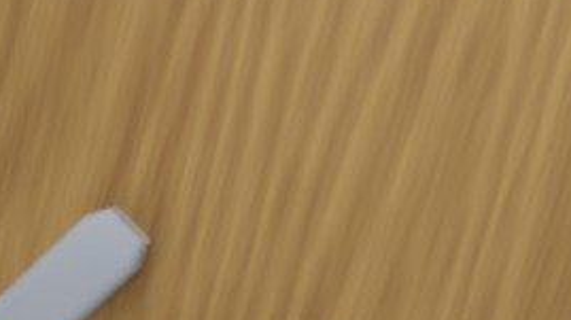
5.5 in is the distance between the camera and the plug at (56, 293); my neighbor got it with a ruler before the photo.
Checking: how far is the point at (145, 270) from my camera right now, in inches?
5.6
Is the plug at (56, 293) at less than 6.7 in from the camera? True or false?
True
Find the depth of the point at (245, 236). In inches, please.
5.5
